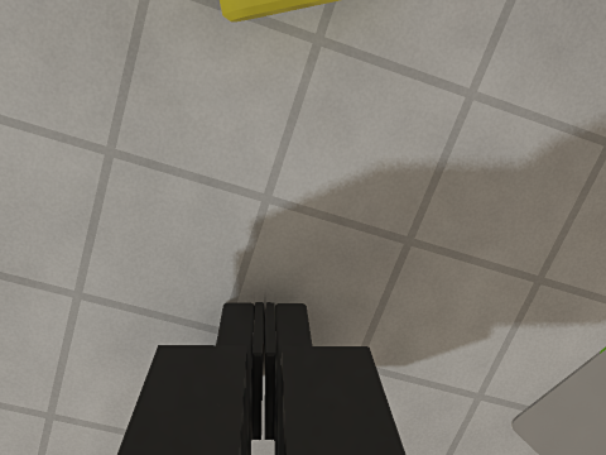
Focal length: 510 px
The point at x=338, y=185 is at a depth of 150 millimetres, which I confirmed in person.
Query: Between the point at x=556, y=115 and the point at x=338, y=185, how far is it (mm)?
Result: approx. 65 millimetres
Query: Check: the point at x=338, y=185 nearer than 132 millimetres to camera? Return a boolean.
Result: false
